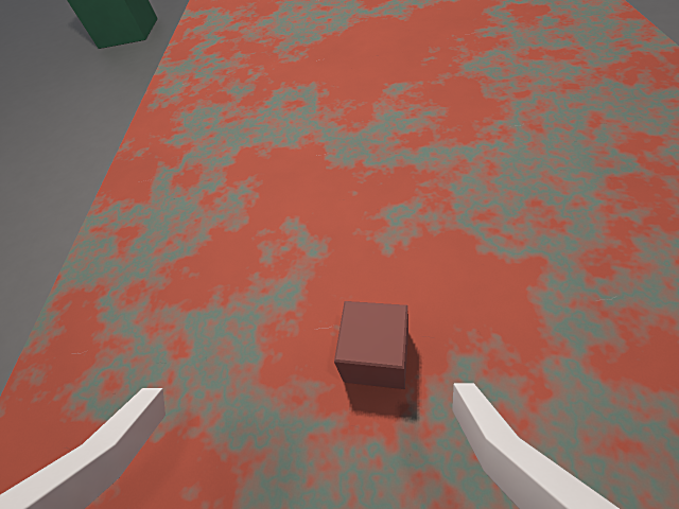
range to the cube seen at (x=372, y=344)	19 centimetres
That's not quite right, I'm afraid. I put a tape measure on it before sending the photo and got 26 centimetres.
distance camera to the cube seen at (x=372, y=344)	26 centimetres
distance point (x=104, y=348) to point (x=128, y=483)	12 centimetres
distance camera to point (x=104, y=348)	35 centimetres
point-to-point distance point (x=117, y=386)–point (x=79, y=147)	304 centimetres
